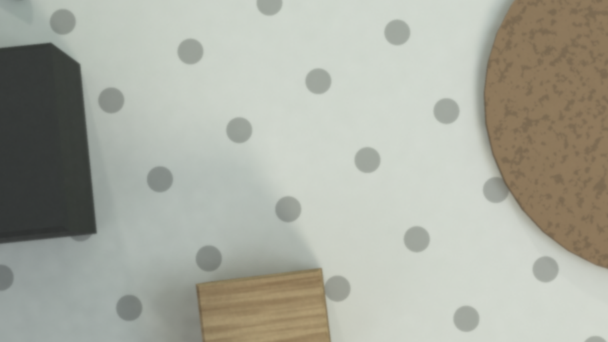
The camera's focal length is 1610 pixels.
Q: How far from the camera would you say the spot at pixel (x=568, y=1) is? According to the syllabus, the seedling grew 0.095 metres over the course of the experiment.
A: about 0.389 metres
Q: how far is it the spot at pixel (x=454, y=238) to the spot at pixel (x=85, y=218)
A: about 0.089 metres
